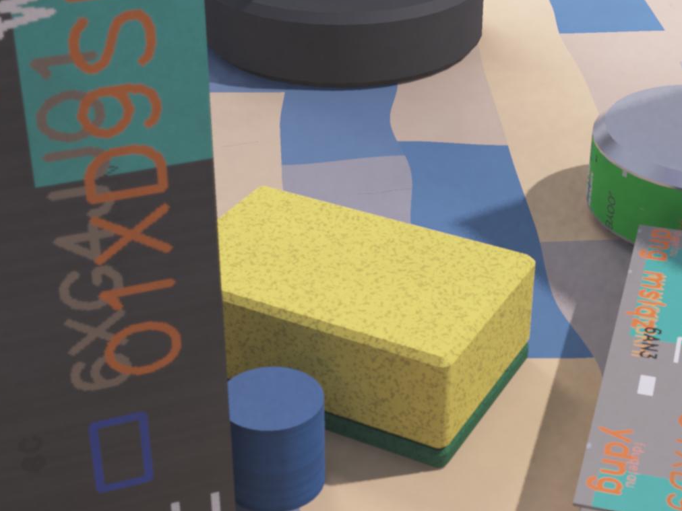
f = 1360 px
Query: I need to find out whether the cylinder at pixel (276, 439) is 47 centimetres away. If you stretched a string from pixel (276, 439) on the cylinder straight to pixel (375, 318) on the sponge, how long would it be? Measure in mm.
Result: Measured in 3D, the distance from pixel (276, 439) on the cylinder to pixel (375, 318) on the sponge is 48 mm.
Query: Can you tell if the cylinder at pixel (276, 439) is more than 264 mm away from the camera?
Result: yes
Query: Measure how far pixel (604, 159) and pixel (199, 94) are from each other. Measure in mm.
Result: As the crow flies, pixel (604, 159) to pixel (199, 94) is 241 mm.
